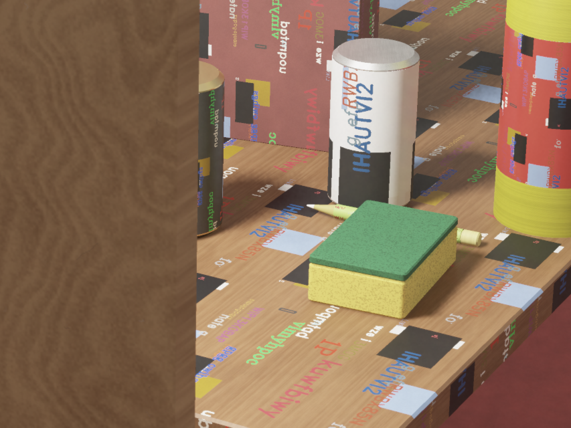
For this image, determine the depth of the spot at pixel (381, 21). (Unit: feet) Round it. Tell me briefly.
The distance between the lens and the spot at pixel (381, 21) is 7 feet.
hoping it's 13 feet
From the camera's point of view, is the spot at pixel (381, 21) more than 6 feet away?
yes
